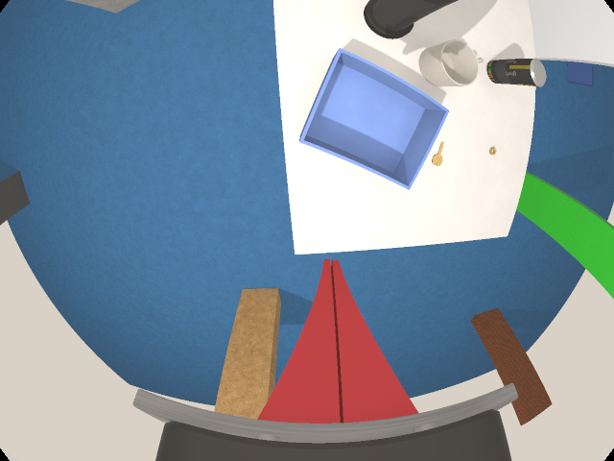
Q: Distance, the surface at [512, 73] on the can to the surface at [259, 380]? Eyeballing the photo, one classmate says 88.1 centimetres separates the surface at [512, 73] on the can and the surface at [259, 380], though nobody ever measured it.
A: 147.1 centimetres
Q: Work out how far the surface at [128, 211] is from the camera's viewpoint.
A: 131.7 centimetres
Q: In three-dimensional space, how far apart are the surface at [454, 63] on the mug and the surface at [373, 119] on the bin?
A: 21.3 centimetres
